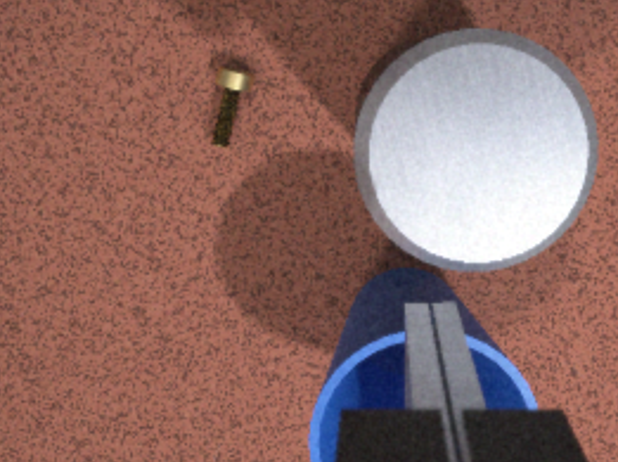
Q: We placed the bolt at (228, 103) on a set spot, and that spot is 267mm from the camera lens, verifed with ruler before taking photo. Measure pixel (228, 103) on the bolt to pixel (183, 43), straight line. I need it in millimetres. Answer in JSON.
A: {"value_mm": 29}
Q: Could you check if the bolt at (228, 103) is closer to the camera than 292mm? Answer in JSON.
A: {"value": true}
